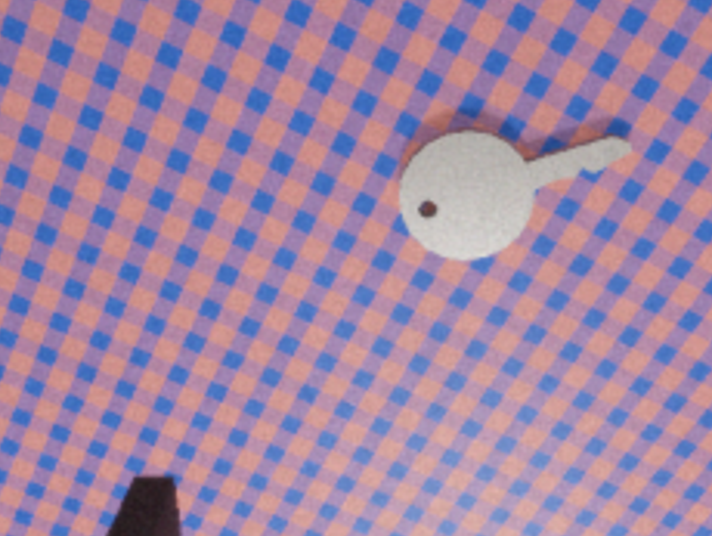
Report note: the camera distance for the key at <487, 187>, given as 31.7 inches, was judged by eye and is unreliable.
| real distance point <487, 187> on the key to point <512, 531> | 3.6 inches |
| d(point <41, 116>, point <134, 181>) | 0.9 inches |
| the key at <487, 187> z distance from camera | 7.8 inches |
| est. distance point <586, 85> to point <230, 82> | 2.8 inches |
